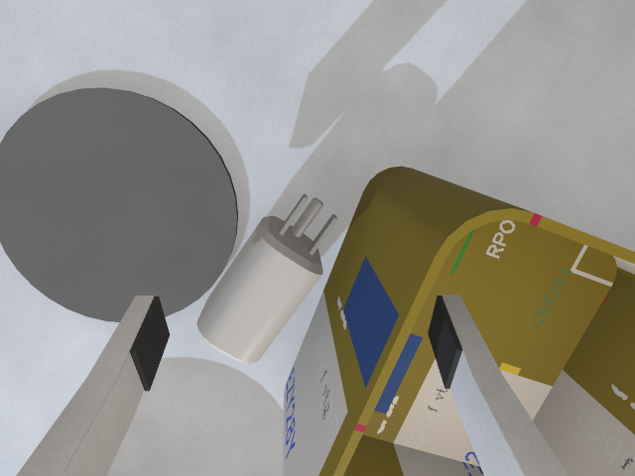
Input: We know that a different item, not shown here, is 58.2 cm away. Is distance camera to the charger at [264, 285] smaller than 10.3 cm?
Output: No.
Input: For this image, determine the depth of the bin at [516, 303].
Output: About 18.1 cm.
